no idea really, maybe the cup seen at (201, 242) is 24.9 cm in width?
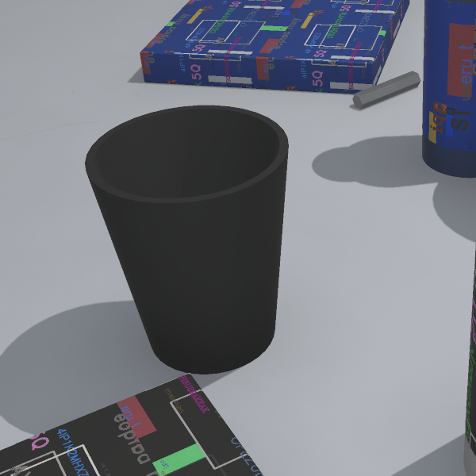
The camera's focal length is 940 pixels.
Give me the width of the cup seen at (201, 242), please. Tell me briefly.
6.1 cm wide.
